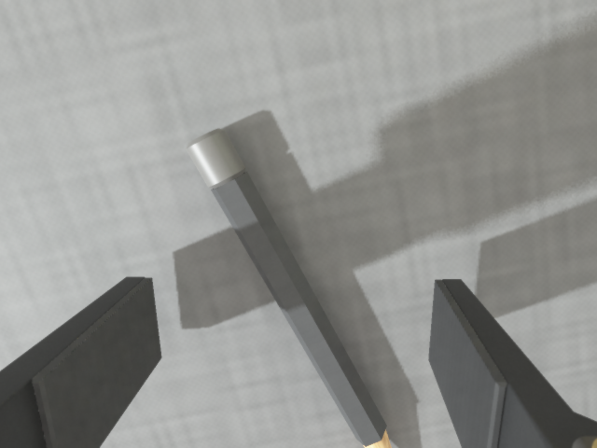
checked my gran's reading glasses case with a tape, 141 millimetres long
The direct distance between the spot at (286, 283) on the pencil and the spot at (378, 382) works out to 47 millimetres.
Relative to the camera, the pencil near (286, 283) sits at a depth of 106 millimetres.
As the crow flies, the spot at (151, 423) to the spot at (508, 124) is 135 millimetres.
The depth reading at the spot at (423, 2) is 95 millimetres.
